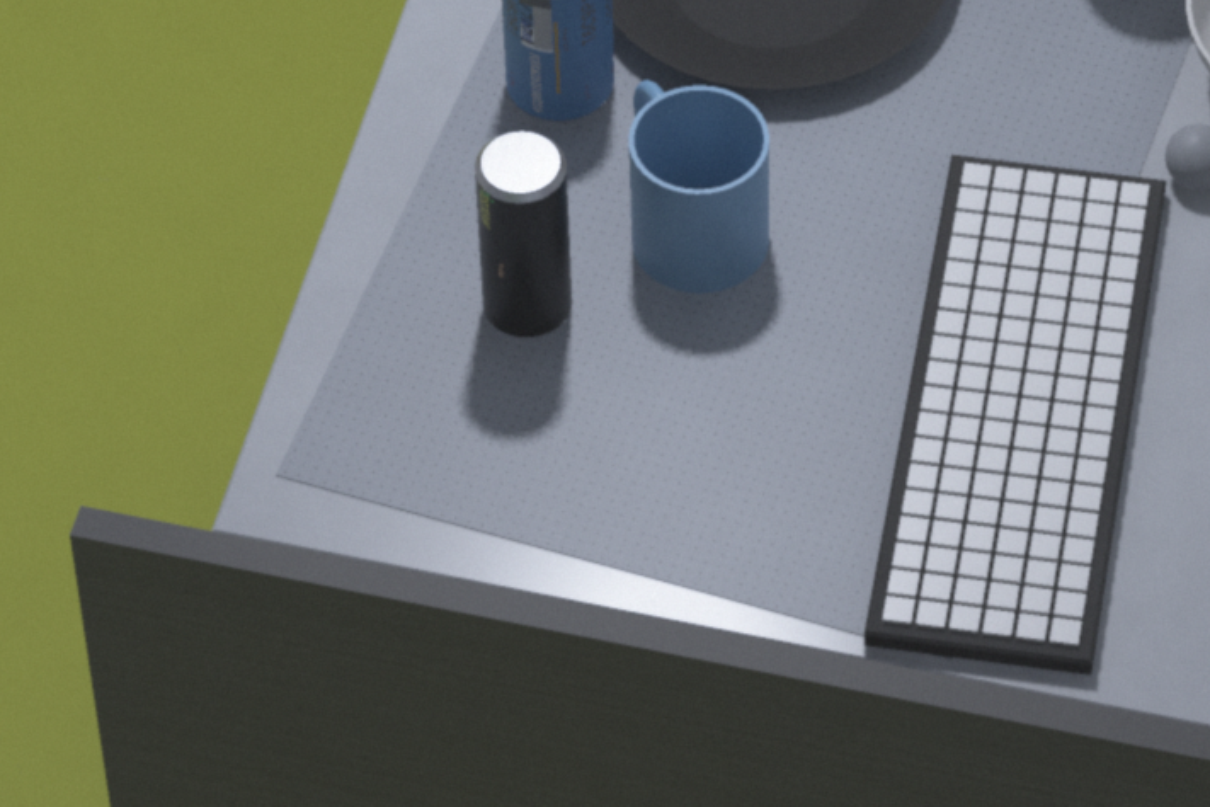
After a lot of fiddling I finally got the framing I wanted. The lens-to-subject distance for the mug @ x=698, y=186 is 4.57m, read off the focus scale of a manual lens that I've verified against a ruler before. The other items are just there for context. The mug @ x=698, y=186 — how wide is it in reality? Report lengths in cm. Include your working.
Distance from the camera = 457.0 cm, as given
Opposite edges: (630, 186), (768, 186)
Apparent size = 768 - 630 = 138 px
Focal length ≈ 6140 px
True size = distance from the camera · apparent size / focal length = 457.0 · 138 / 6140 = 10.3 cm
